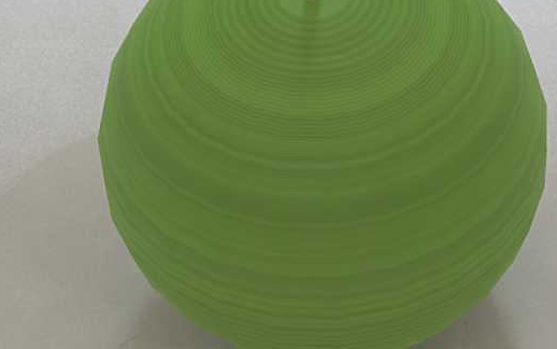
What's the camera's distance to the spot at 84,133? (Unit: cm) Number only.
40.8
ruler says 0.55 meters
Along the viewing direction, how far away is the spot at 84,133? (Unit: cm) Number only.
55
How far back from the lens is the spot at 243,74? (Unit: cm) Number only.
43.5
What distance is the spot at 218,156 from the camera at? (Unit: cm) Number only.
43.4
